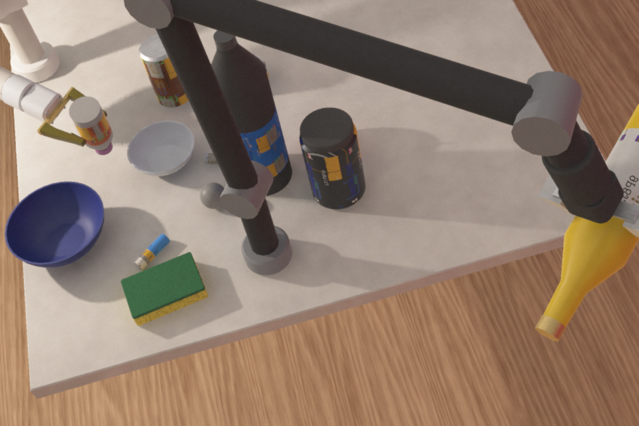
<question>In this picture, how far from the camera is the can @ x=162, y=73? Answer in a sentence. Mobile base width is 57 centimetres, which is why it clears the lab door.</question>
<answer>The can @ x=162, y=73 sits about 158.6 centimetres away.</answer>
